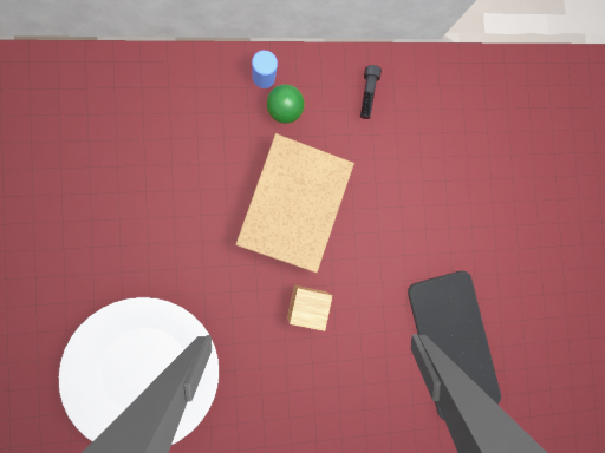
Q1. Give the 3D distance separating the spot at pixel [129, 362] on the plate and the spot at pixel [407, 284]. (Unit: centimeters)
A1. 30.6 centimeters.

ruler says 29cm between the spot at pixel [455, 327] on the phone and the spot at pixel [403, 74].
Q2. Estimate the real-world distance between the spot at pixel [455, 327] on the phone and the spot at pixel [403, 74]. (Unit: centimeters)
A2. 29 centimeters.

